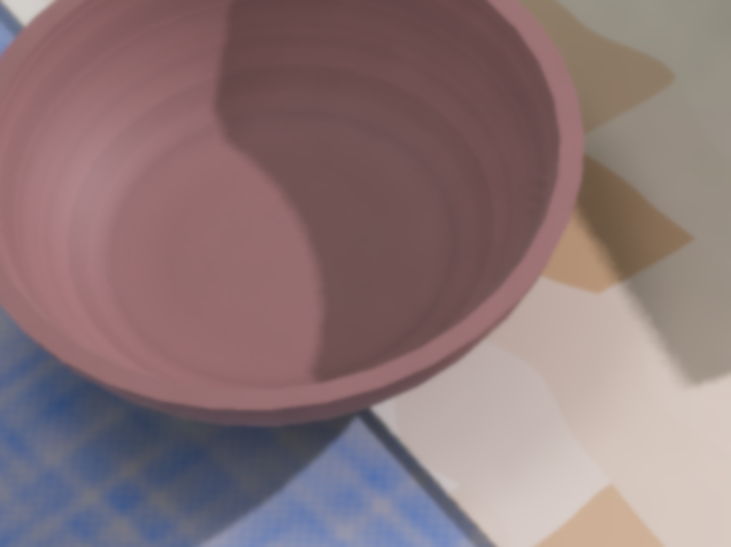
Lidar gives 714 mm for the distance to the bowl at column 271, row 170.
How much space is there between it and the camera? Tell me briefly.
I'll go with the given 714 mm.
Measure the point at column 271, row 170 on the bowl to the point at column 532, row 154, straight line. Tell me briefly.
Straight line: 37 mm.
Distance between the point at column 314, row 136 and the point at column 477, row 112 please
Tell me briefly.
It comes to 23 mm.
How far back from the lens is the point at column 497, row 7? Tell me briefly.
Depth: 702 mm.
